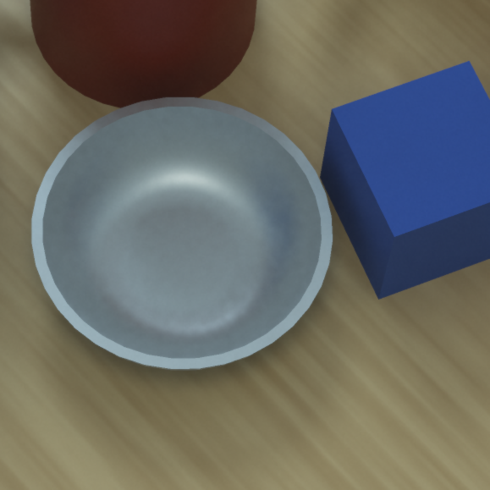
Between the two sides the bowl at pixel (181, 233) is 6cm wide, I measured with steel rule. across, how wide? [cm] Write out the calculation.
True size ≈ 6.0 cm (as stated)
No estimate is needed, so the answer is 6.0 cm.
